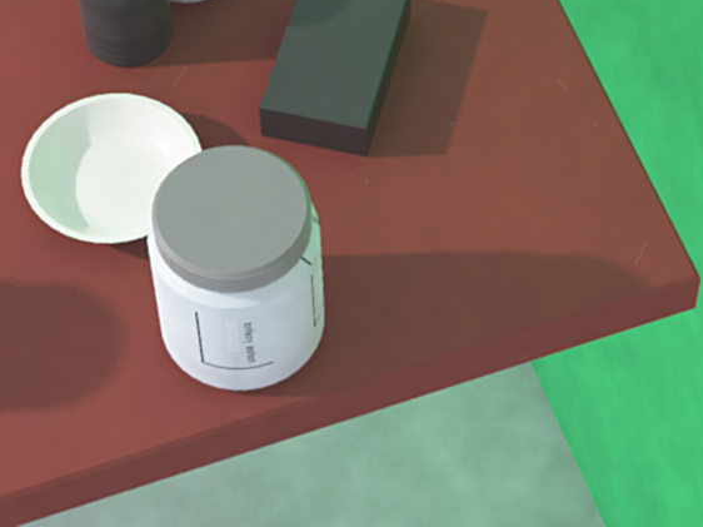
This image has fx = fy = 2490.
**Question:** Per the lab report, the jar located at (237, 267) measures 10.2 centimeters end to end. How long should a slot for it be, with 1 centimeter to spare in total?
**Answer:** It works out to 11.2 centimeters.

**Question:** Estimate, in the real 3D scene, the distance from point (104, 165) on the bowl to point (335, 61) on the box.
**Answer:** As the crow flies, point (104, 165) on the bowl to point (335, 61) on the box is 10.9 centimeters.

